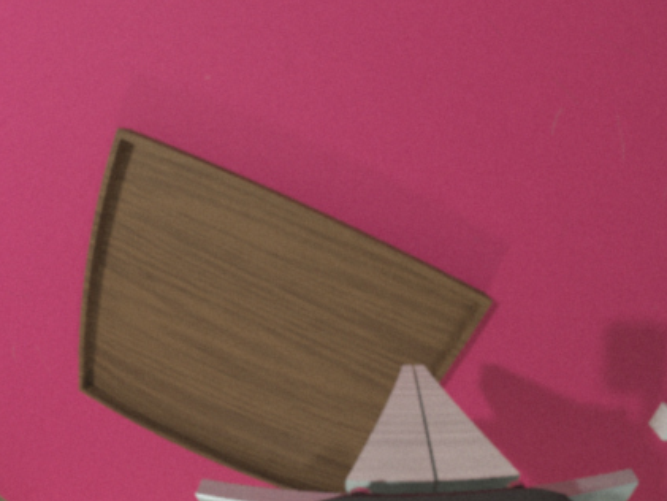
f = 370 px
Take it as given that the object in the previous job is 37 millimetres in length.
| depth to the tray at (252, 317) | 209 millimetres |
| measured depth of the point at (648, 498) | 236 millimetres |
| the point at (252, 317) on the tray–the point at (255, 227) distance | 52 millimetres |
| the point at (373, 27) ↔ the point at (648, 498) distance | 508 millimetres |
